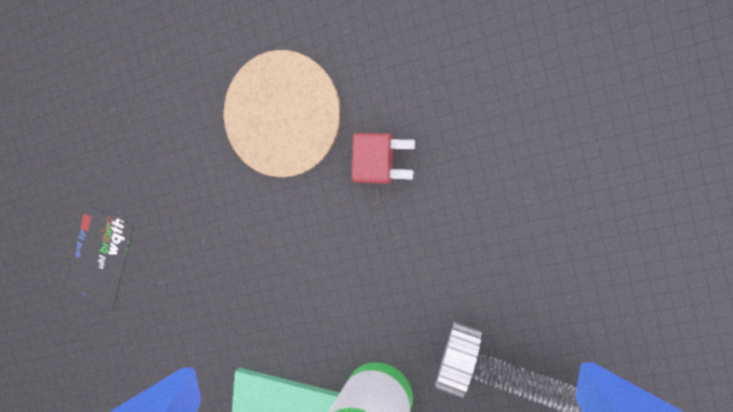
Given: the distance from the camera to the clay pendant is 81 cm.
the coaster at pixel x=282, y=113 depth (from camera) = 37 cm.
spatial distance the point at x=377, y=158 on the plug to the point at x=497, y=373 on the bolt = 17.3 cm.
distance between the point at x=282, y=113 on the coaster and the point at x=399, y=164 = 10.2 cm.
